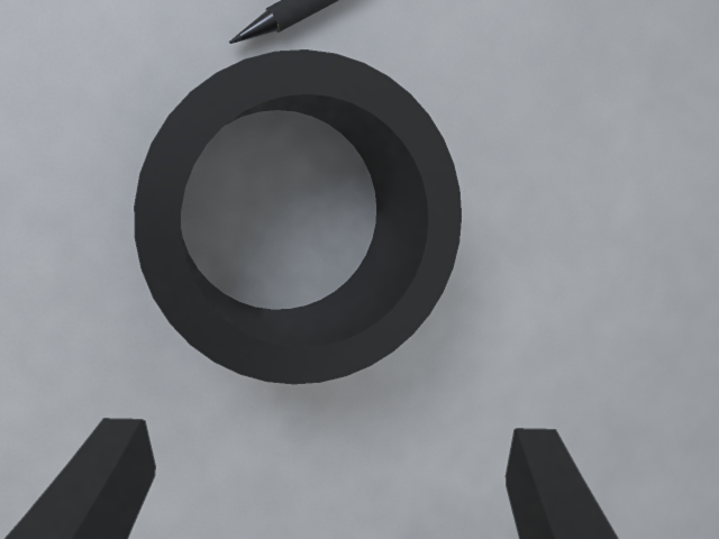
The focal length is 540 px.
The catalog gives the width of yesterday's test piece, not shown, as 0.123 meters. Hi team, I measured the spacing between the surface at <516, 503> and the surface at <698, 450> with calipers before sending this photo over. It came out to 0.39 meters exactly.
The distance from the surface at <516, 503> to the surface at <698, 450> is 0.39 meters.
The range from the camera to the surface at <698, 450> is 0.43 meters.
